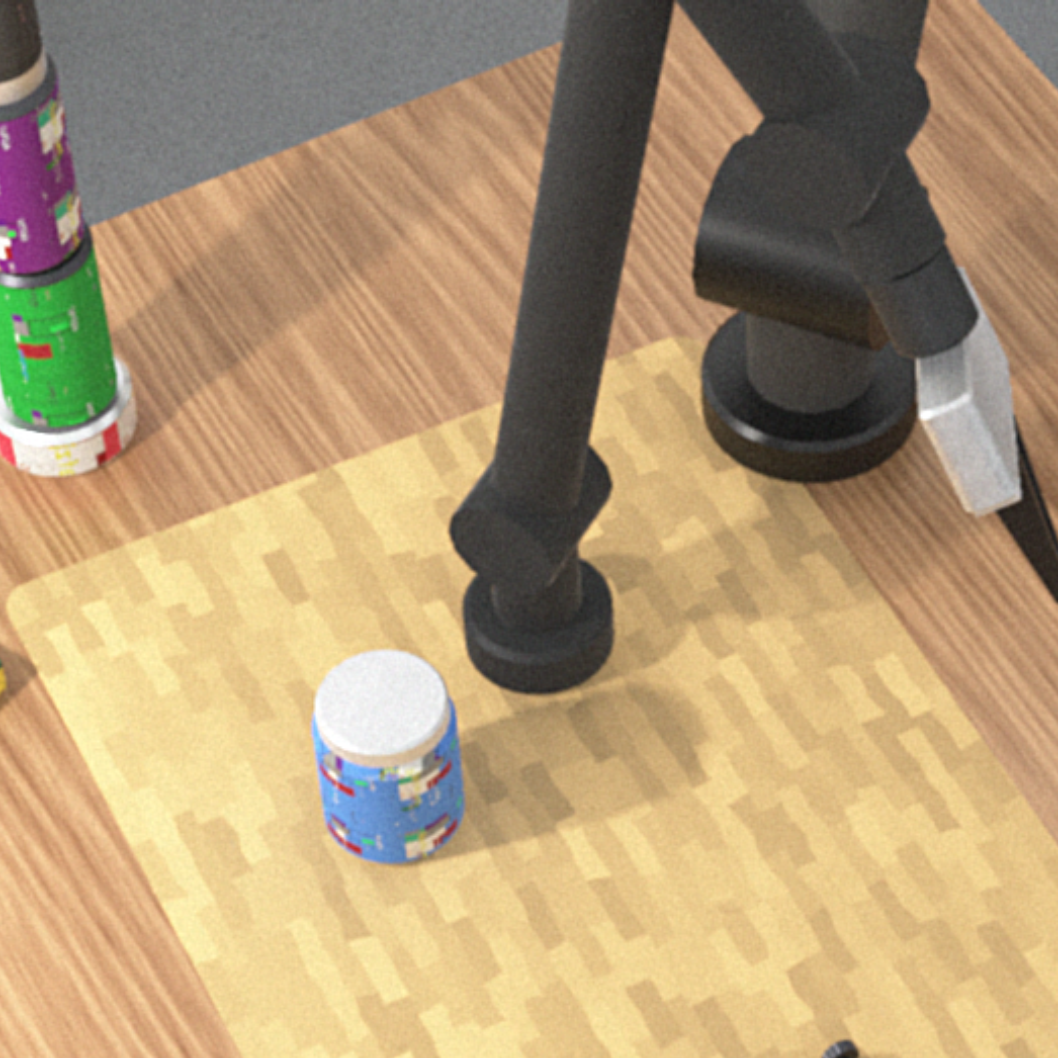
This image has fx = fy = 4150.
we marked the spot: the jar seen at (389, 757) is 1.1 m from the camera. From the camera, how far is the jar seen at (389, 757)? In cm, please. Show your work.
Depth: about 110.0 cm, as given
There's nothing to calculate: the depth is 110.0 cm.
